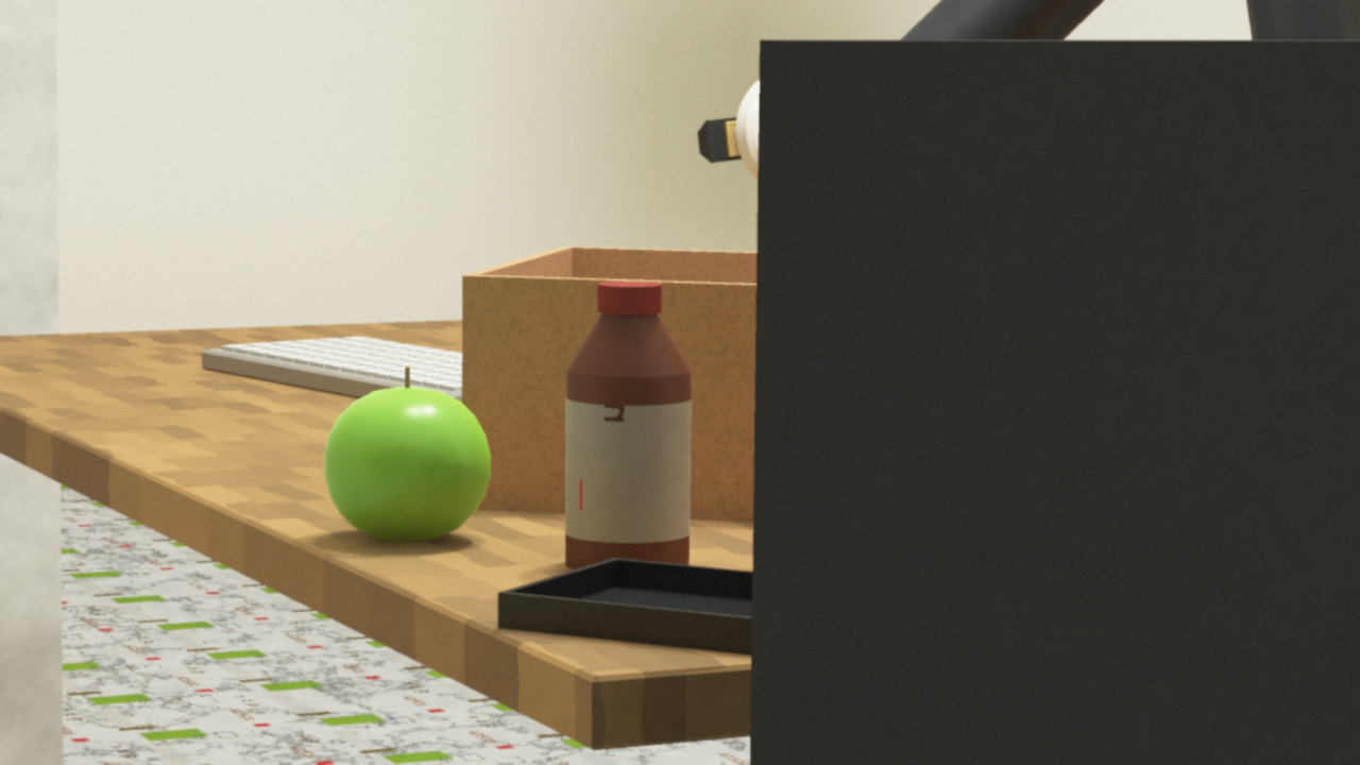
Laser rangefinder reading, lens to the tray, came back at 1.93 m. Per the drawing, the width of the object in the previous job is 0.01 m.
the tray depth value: 1.93 m
